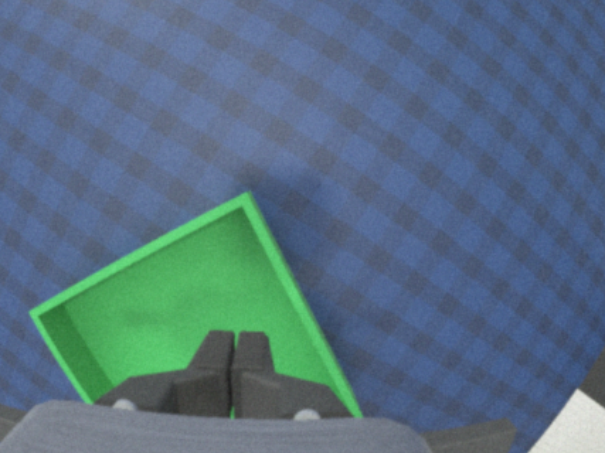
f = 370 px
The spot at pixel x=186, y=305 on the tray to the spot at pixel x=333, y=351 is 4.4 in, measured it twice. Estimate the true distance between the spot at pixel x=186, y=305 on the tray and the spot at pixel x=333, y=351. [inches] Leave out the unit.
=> 4.4
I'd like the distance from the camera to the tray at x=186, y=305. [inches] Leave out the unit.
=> 9.7
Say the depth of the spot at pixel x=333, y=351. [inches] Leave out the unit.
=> 10.4
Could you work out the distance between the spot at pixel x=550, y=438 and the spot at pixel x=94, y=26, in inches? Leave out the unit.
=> 98
